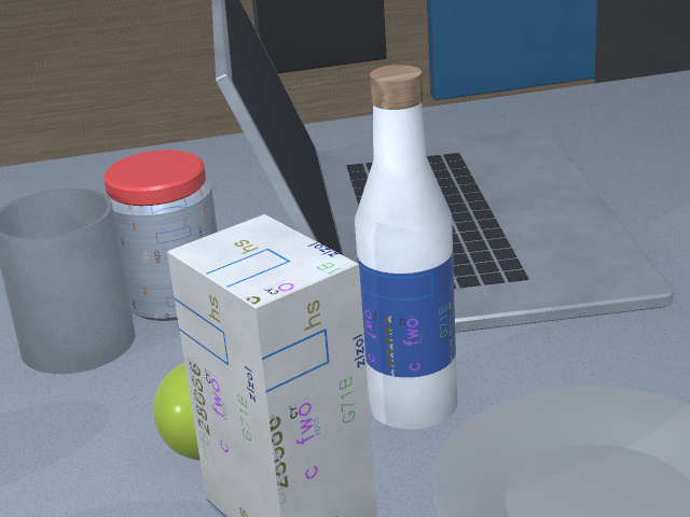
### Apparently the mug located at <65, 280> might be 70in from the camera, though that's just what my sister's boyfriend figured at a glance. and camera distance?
The depth at the mug located at <65, 280> is 32in.

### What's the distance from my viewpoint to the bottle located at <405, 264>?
The distance between the lens and the bottle located at <405, 264> is 27in.

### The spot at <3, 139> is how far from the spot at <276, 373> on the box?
Measured in 3D, the distance from the spot at <276, 373> on the box to the spot at <3, 139> is 112in.

